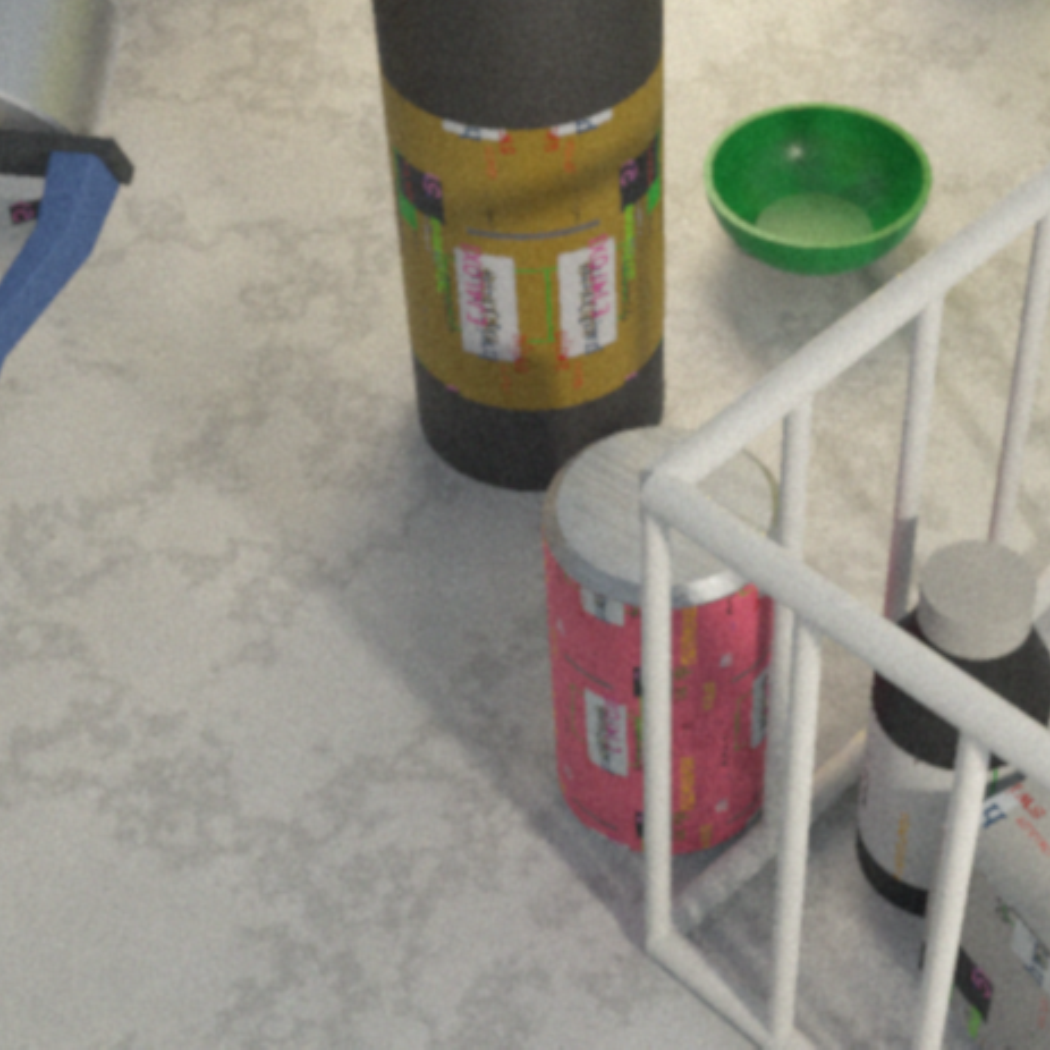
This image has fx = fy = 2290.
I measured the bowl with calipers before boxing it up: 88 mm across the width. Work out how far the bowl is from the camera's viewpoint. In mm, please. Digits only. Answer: 931
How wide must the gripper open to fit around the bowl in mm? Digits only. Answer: 88
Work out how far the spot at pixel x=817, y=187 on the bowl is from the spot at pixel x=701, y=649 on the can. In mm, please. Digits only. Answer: 341
